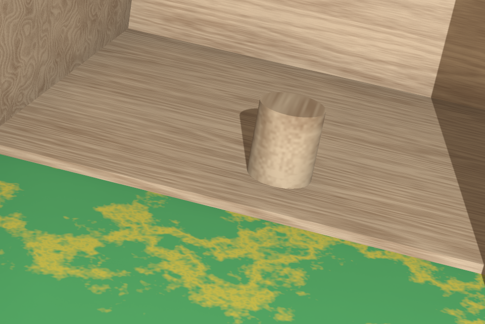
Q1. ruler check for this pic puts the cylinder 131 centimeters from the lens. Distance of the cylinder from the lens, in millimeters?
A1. 1310

